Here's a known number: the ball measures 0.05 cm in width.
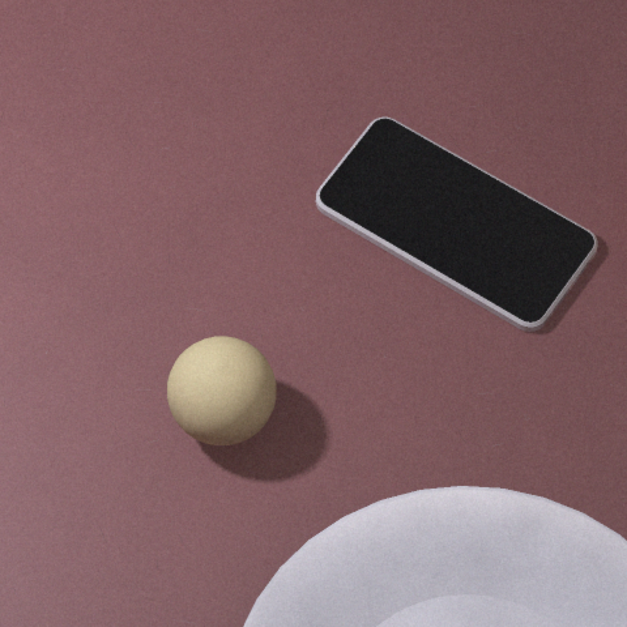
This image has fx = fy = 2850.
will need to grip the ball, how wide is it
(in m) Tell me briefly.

Roughly 0.05 m. The 0.05 cm figure must have the wrong number or unit.

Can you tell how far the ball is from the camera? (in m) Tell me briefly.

Looks like 1.45 m.

